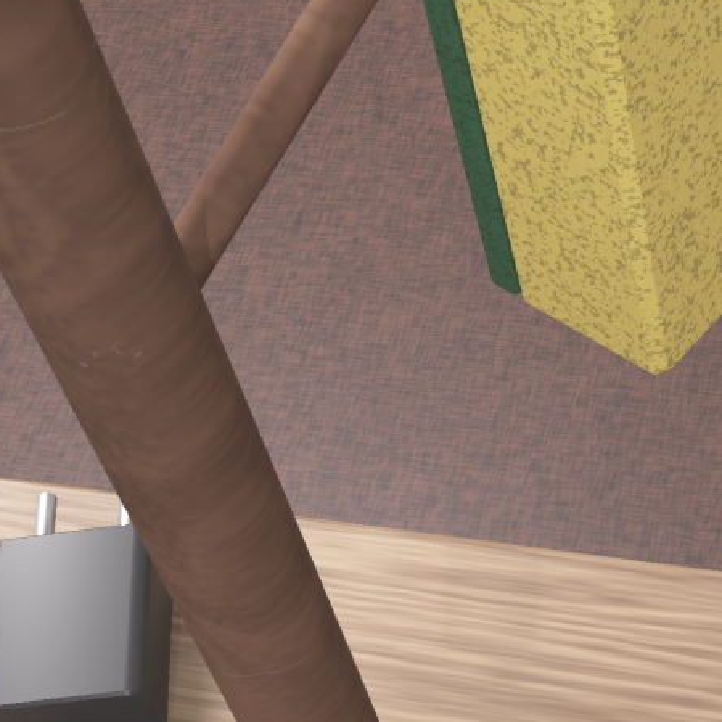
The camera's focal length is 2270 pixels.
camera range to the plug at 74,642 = 471 mm.
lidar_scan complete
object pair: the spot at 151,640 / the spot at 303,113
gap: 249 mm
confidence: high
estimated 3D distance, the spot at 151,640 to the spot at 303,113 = 249 mm.
